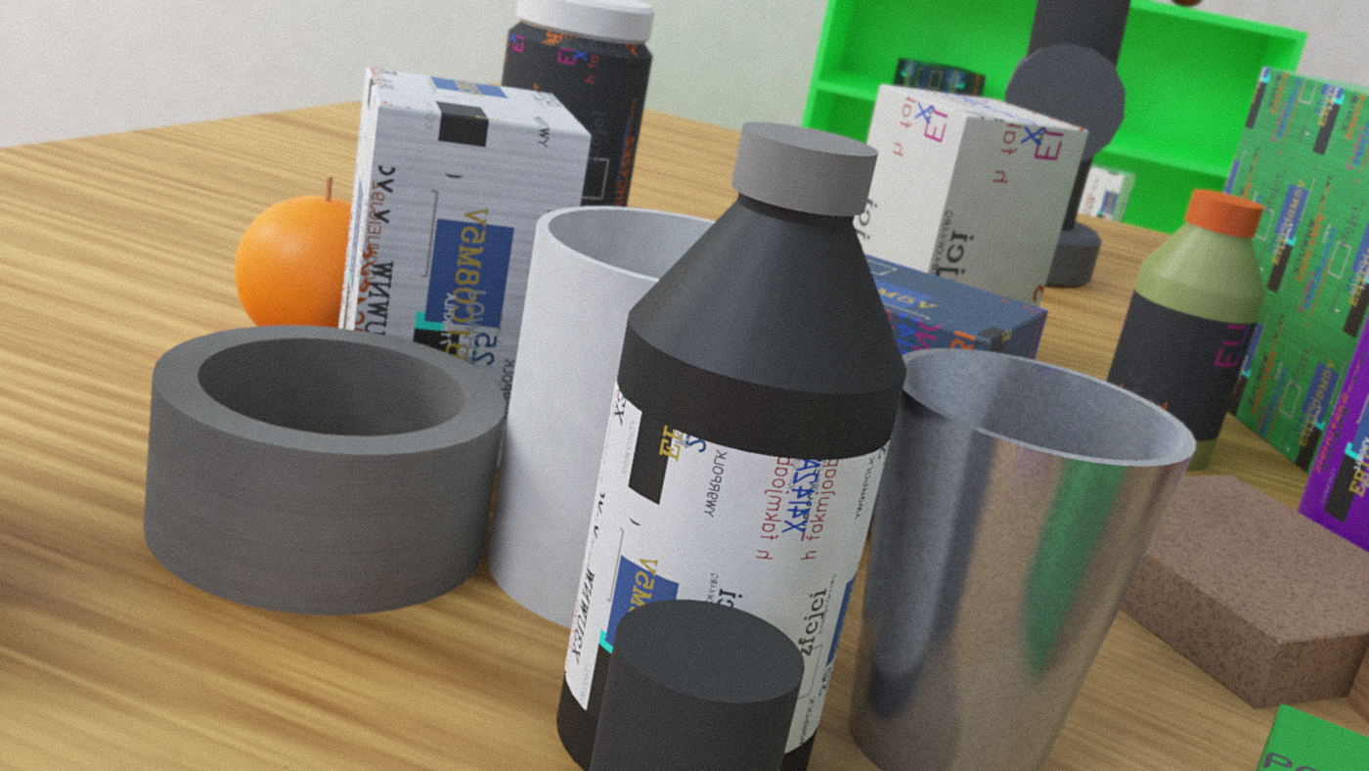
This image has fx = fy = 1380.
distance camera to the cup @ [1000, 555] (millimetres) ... 314
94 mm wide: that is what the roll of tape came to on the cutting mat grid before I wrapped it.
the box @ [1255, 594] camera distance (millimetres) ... 435
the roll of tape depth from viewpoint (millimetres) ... 359
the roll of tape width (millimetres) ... 94
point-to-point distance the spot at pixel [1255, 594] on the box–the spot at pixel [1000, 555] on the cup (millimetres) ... 166
